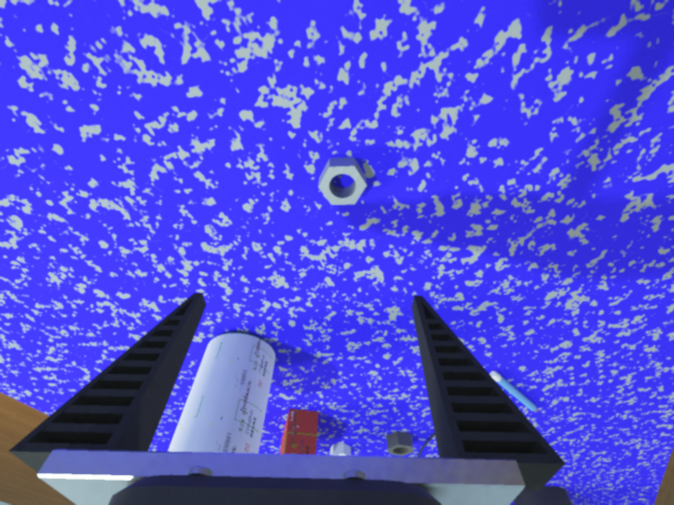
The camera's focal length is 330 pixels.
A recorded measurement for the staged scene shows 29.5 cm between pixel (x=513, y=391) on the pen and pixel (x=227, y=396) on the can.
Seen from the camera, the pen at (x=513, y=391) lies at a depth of 35.9 cm.
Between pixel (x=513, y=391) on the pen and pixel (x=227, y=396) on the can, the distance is 29.5 cm.
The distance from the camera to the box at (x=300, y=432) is 38.3 cm.
